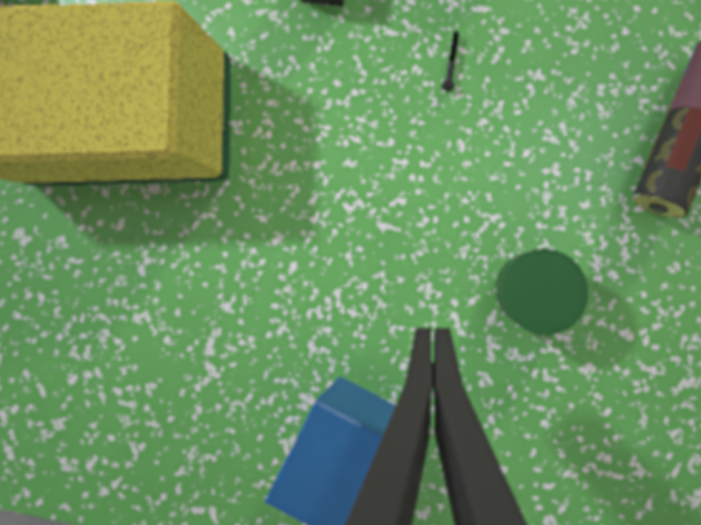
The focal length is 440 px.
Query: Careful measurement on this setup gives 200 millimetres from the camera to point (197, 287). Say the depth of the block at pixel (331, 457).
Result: approx. 150 millimetres
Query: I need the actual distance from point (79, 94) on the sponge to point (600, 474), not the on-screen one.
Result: approx. 236 millimetres
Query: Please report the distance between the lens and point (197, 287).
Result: 200 millimetres
